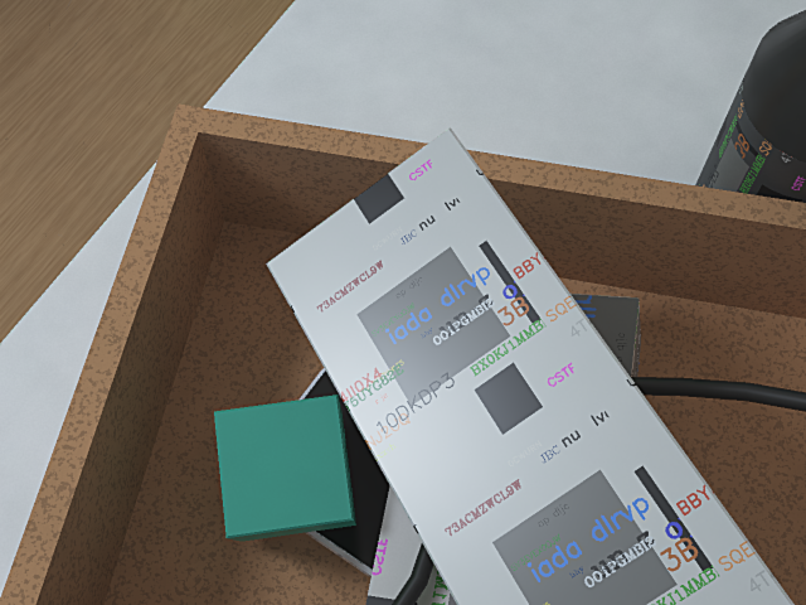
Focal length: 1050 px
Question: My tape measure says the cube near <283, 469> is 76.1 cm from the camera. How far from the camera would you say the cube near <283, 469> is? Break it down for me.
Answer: Depth = 76.1 cm, as given
No estimate is needed, so the answer is 76.1 cm.
